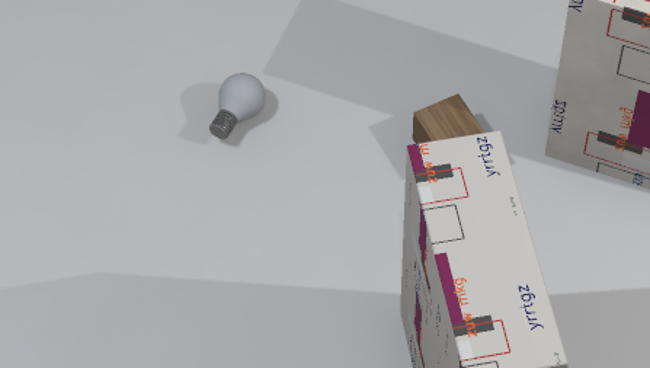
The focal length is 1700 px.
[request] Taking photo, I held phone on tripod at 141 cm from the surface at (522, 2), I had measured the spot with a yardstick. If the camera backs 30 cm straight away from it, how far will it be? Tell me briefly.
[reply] Going by the figure you gave, it's 171 cm.
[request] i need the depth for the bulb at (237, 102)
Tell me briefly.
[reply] The depth of the bulb at (237, 102) is 132 cm.
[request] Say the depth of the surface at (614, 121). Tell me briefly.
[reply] Along the camera's viewing axis, the surface at (614, 121) is 126 cm out.
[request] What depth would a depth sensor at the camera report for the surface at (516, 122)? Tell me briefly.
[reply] The distance between the lens and the surface at (516, 122) is 134 cm.
